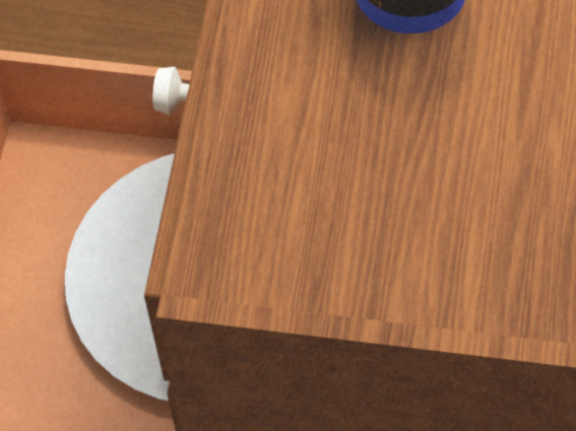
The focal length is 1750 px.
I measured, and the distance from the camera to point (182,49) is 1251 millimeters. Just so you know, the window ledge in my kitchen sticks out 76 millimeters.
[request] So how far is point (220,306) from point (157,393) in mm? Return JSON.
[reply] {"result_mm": 269}
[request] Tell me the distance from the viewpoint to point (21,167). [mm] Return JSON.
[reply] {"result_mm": 982}
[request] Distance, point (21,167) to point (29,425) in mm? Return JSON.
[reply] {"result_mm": 157}
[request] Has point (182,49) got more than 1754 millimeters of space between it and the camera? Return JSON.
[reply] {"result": false}
